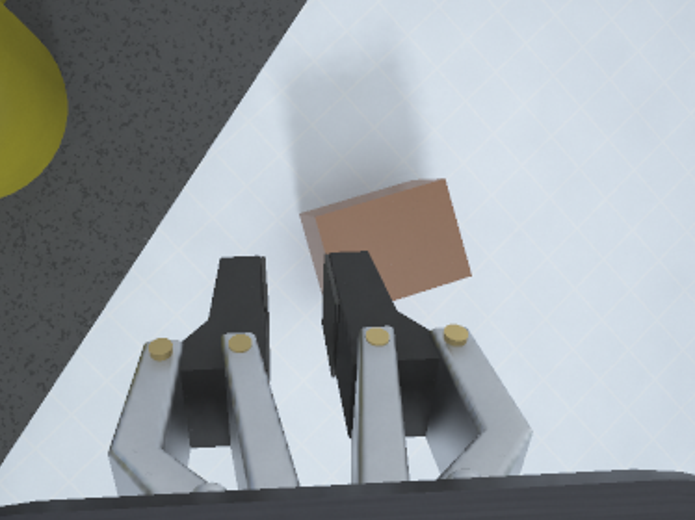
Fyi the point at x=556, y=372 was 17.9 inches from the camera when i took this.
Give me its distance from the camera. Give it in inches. 17.9 inches.
